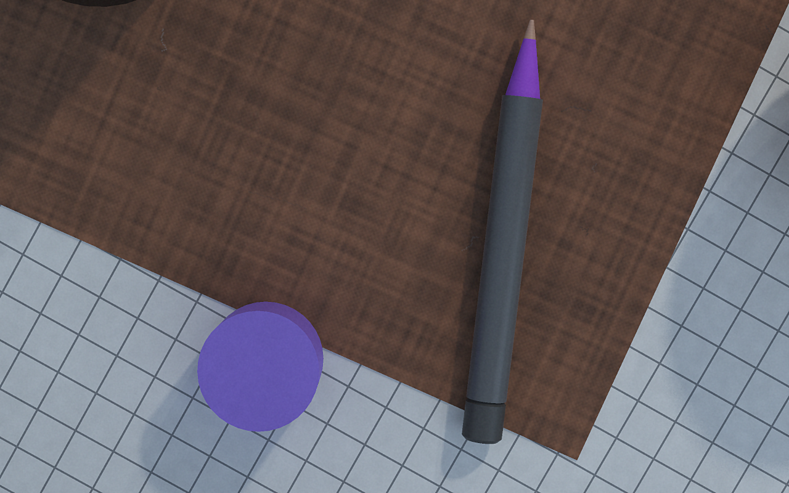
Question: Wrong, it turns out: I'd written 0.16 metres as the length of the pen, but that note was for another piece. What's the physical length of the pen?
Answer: around 0.111 metres

